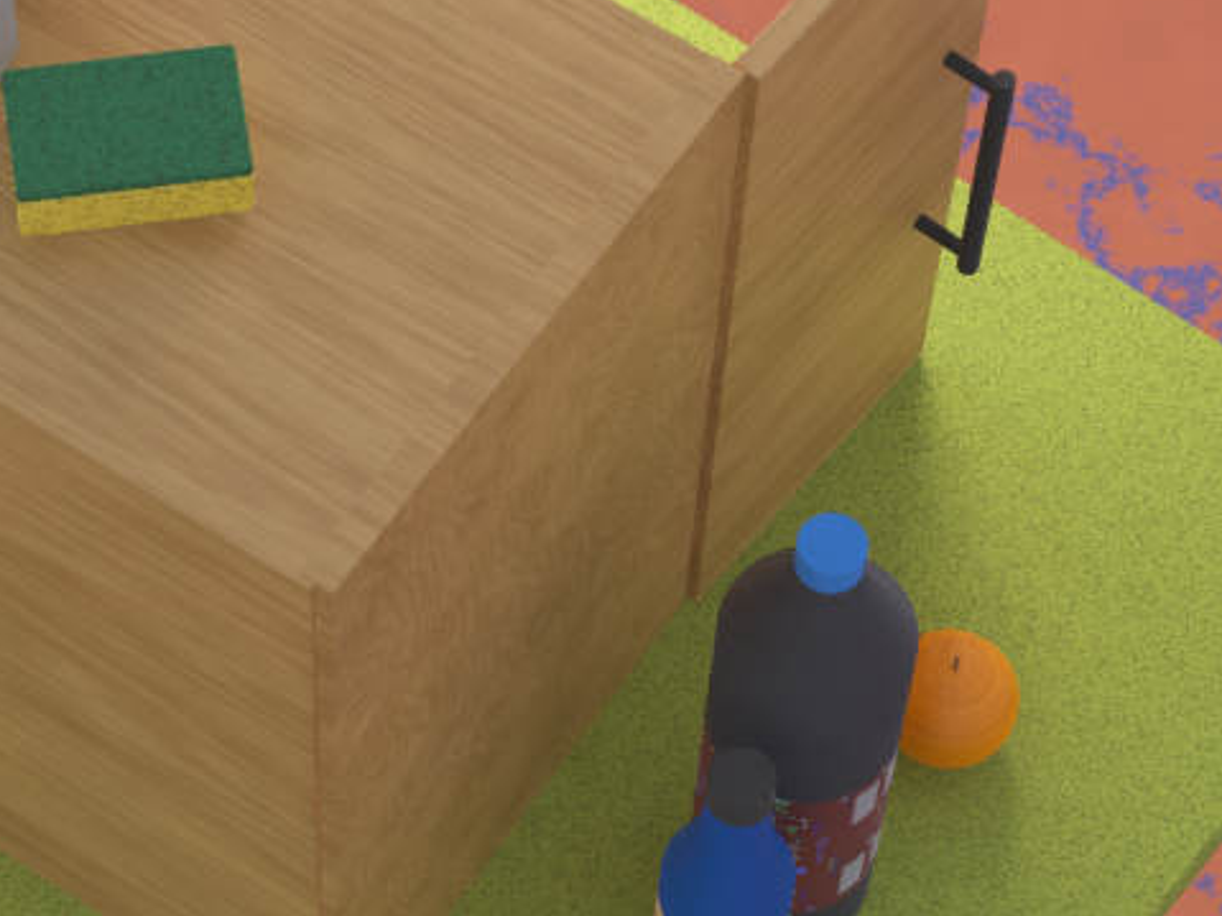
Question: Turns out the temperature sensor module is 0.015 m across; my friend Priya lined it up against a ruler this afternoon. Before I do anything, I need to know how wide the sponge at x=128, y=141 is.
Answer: Something like 0.09 m.

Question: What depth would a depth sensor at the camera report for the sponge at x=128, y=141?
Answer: That's 1.96 m.

